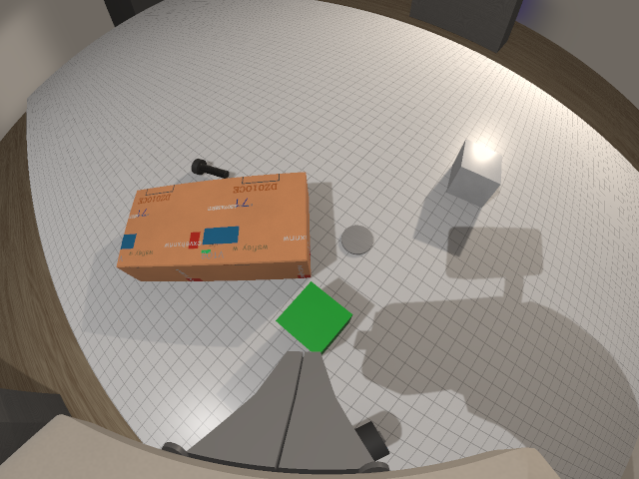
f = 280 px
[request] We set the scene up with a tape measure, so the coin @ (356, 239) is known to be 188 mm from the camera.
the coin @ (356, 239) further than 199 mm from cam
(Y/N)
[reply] N.
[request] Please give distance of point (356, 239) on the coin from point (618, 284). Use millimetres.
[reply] It comes to 274 mm.
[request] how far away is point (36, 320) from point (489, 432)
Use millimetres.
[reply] 1493 mm
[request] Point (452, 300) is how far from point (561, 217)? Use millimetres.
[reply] Straight line: 154 mm.
